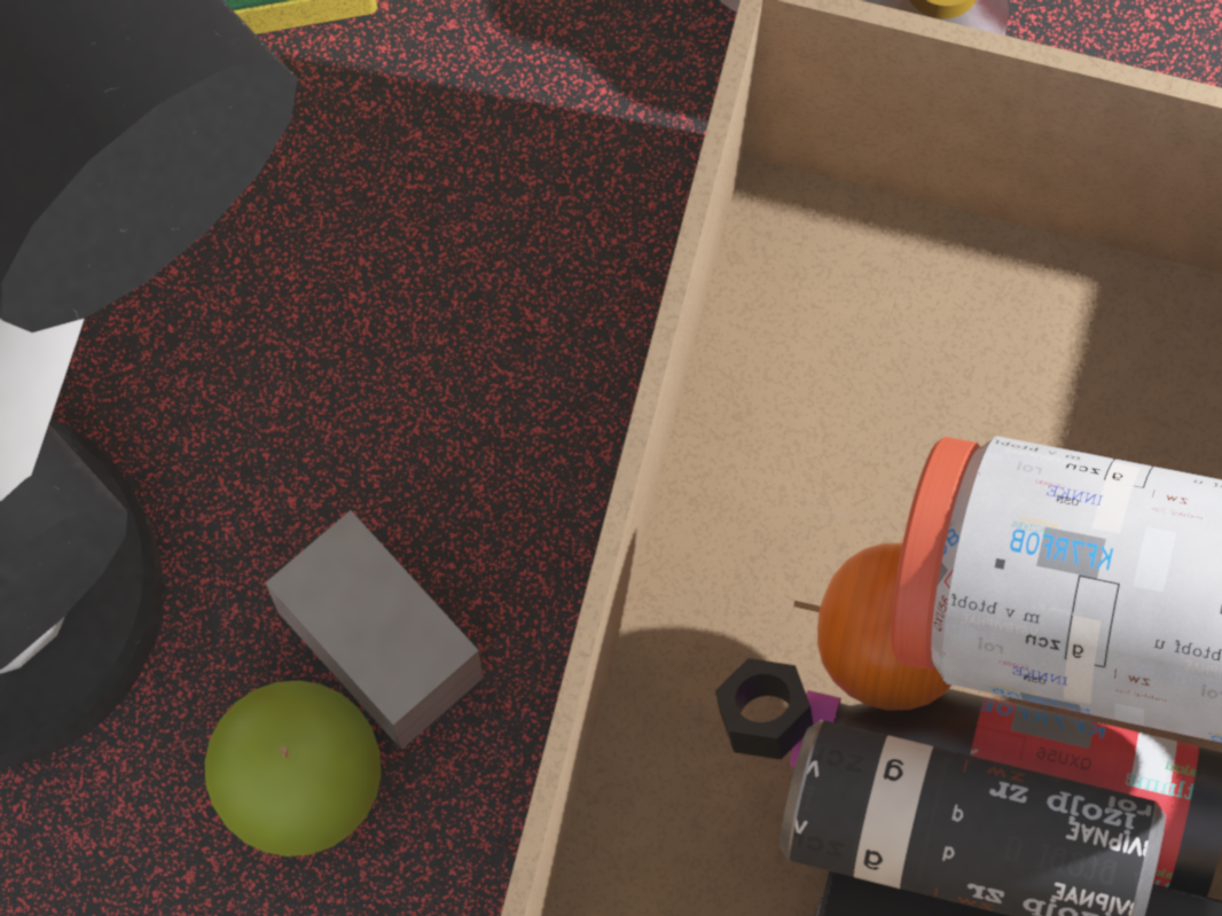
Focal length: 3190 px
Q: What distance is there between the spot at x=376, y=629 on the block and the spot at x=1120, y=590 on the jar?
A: 30.4 centimetres
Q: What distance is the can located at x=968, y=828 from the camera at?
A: 114.3 centimetres
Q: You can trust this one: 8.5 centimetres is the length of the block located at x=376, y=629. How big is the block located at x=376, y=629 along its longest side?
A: 8.5 centimetres
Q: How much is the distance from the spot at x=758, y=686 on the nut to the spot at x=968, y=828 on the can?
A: 11.2 centimetres
